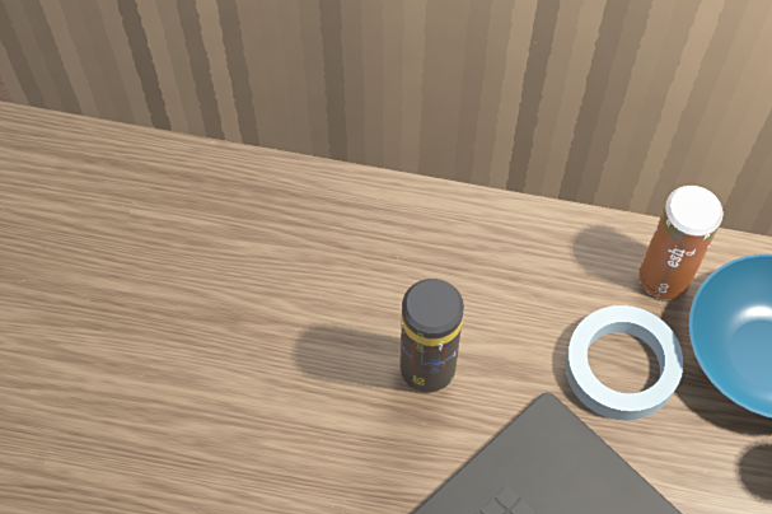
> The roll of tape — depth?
113.6 centimeters.
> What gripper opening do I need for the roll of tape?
10.8 centimeters.
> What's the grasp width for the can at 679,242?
5 centimeters.
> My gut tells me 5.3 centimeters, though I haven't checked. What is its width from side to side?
5 centimeters.
